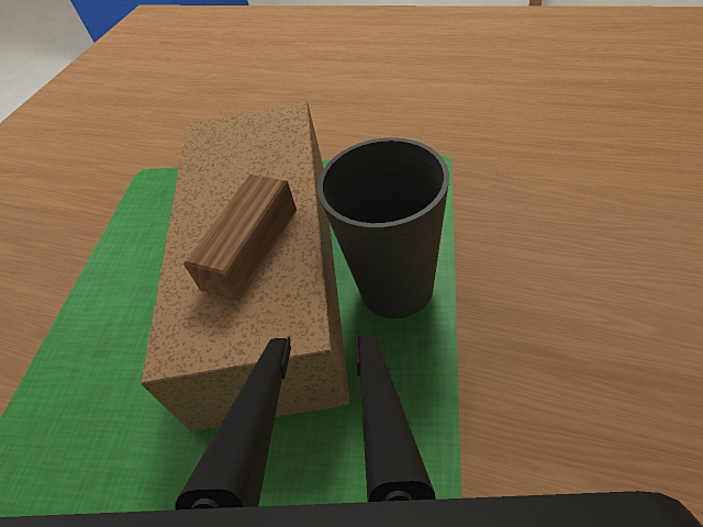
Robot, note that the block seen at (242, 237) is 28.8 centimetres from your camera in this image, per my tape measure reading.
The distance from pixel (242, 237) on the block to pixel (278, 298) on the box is 4 centimetres.
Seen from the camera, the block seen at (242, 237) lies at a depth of 28.8 centimetres.
